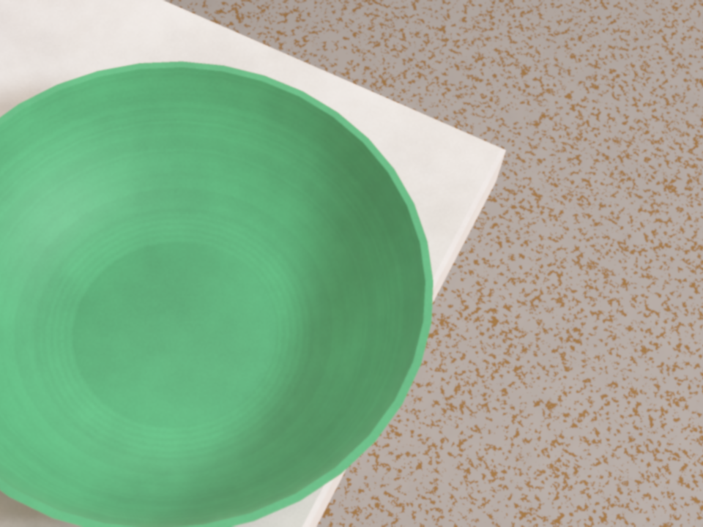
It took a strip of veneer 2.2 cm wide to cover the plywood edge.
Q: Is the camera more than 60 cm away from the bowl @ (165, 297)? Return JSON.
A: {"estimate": false}
